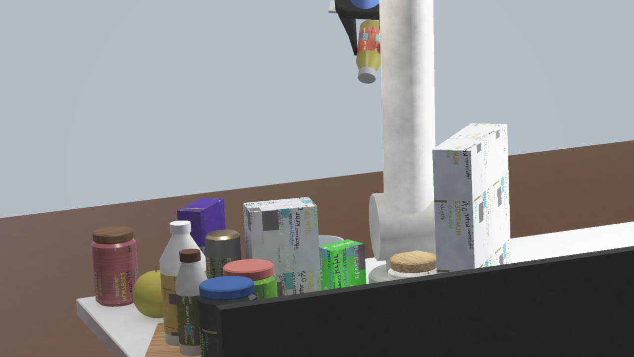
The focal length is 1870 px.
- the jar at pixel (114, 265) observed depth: 10 feet
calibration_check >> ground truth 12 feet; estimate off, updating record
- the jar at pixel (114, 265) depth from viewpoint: 12 feet
